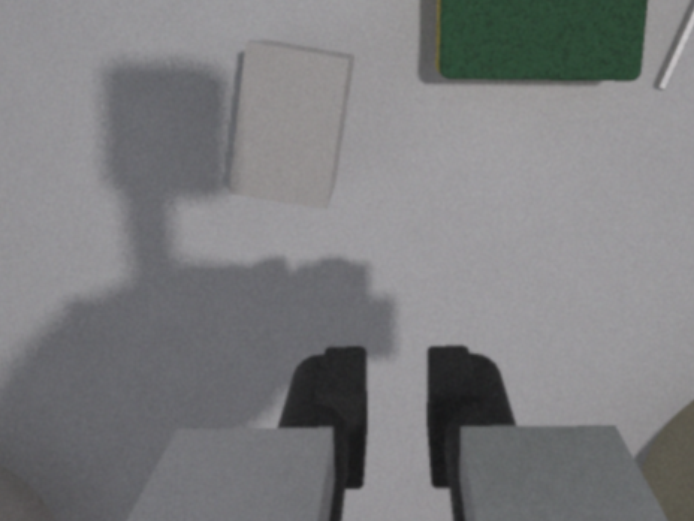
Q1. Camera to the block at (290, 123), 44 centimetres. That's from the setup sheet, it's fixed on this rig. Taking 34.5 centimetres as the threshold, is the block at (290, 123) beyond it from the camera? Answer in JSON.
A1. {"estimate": true}

